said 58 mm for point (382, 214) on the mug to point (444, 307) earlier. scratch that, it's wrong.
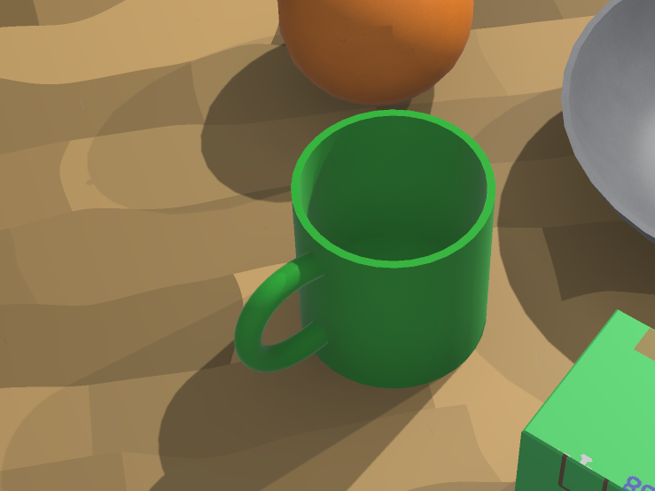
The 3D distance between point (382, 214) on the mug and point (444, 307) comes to 74 mm.
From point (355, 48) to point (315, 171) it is 76 mm.
